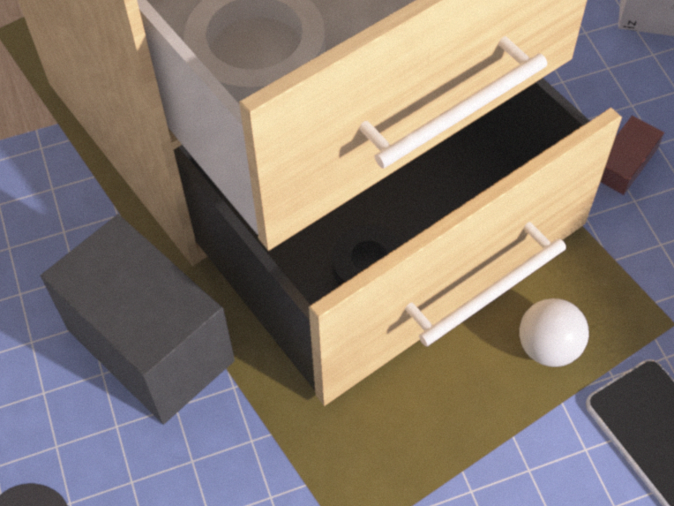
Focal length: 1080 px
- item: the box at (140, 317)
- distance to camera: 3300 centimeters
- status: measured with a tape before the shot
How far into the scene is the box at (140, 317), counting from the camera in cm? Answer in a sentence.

Roughly 83.9 centimeters. The 3300 centimeters figure must have the wrong number or unit.

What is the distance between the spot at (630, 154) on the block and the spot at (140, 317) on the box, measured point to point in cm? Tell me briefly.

About 47.6 centimeters.

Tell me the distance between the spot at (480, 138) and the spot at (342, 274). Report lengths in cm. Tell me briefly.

Approximately 20.8 centimeters.

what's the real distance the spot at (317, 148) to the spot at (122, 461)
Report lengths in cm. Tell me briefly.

Just about 33.4 centimeters.

